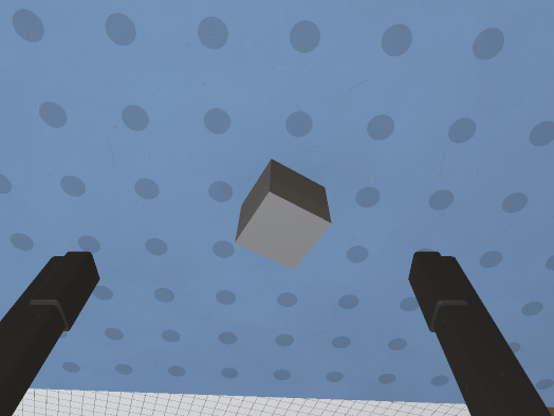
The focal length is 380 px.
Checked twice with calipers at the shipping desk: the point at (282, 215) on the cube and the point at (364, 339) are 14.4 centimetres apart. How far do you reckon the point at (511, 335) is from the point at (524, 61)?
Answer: About 18.9 centimetres.
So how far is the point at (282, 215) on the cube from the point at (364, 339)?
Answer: 14.4 centimetres.
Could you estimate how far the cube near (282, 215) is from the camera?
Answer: About 17.5 centimetres.
